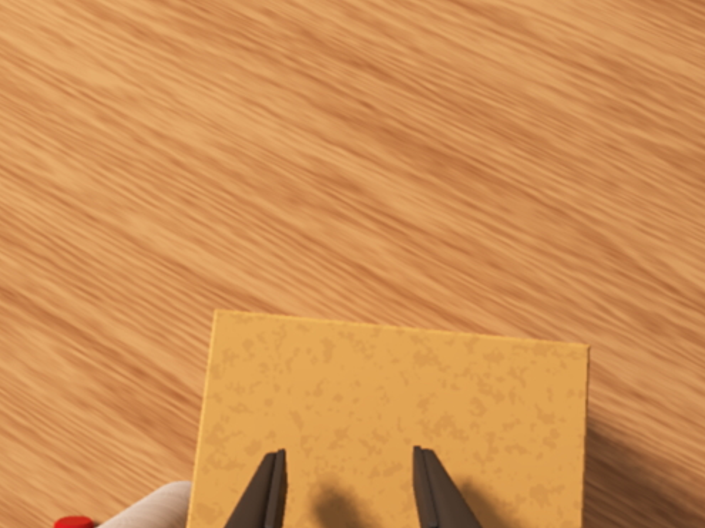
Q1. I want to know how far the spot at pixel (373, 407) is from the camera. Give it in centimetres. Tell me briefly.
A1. 12.4 cm, roughly.

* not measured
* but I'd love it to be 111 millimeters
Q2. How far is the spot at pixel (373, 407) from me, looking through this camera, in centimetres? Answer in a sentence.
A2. It's roughly 12.4 cm from the lens.

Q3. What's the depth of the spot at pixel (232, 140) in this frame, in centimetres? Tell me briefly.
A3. About 21.6 cm.

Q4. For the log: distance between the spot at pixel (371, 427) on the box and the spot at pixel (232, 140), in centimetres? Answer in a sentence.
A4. They're about 13.4 cm apart.

